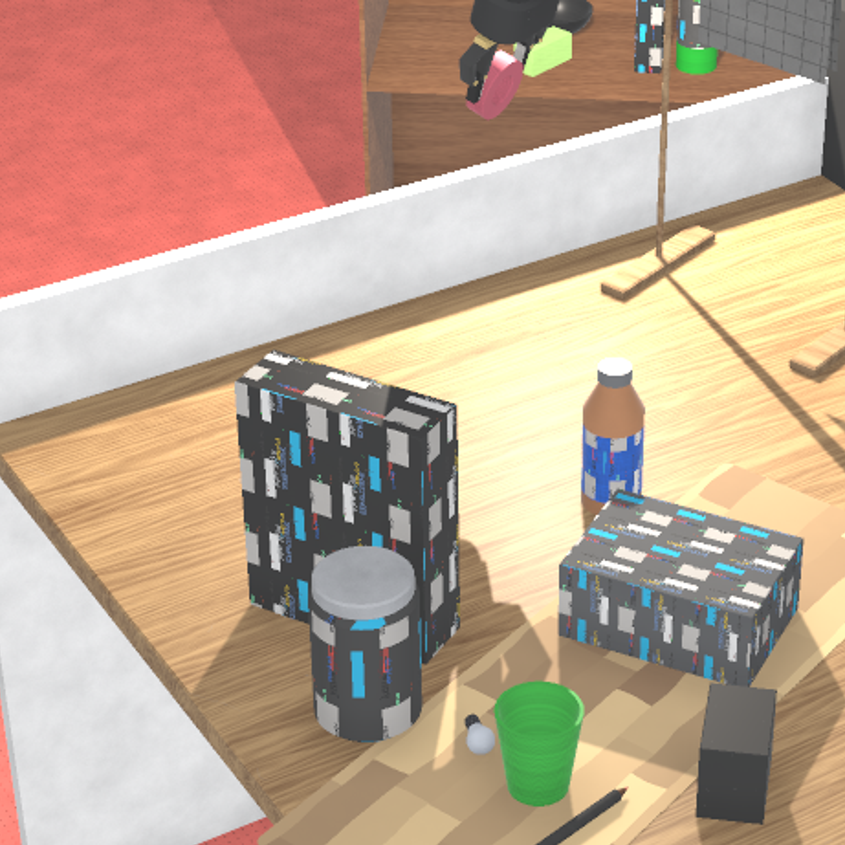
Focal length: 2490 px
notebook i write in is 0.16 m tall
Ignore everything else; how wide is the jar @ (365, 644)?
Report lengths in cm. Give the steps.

Depth ≈ 190.7 cm
Edges: (309, 646), (419, 642)
Size in the image = √((419 − 309)² + (646 − 642)²) = 110 px
Real size = depth × size in the image ÷ focal length = 190.7 × 110 ÷ 2490 = 8.4 cm
